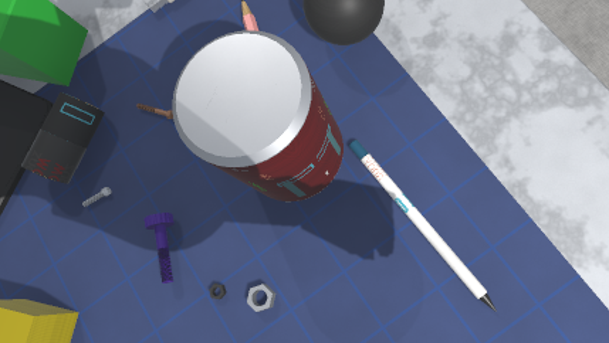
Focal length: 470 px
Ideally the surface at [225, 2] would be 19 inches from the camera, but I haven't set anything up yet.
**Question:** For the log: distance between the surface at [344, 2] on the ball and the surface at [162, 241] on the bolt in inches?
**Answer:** about 8 inches

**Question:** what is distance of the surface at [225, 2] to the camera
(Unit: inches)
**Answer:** about 15.3 inches

